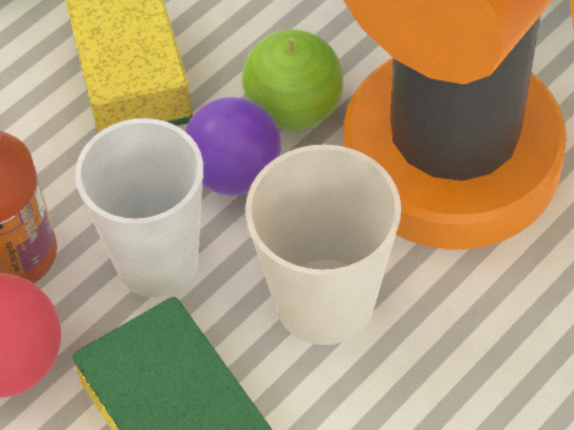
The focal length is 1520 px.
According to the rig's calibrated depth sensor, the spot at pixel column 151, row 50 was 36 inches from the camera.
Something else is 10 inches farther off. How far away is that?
46 inches.
